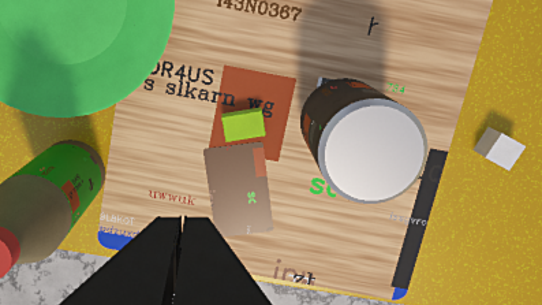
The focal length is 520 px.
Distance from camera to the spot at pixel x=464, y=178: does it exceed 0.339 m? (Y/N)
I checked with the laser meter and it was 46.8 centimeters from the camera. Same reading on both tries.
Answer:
Y
